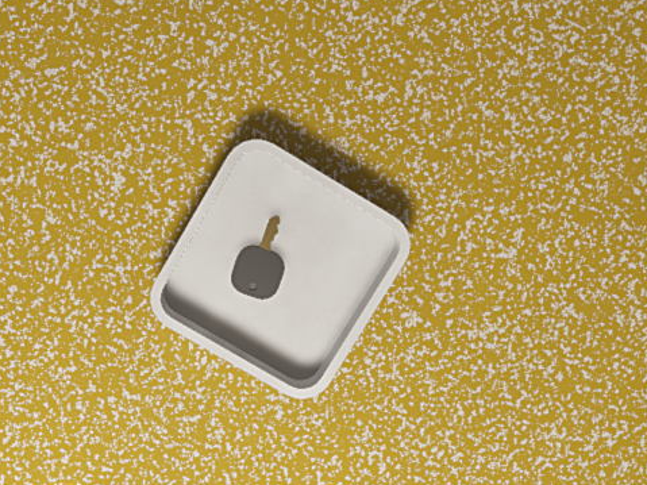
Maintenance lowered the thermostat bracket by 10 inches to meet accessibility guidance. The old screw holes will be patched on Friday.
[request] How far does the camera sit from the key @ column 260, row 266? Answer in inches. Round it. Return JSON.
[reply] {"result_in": 16}
